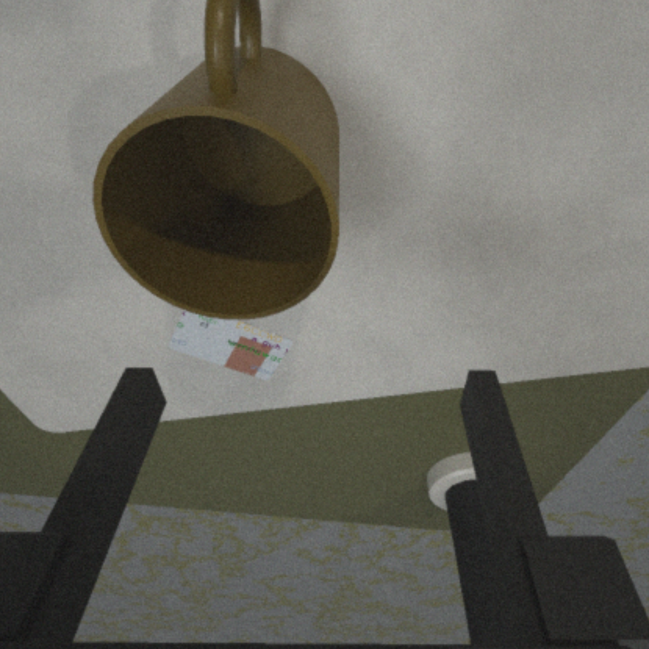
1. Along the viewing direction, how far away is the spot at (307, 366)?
0.38 m
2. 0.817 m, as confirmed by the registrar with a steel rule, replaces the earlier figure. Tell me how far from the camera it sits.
0.817 m
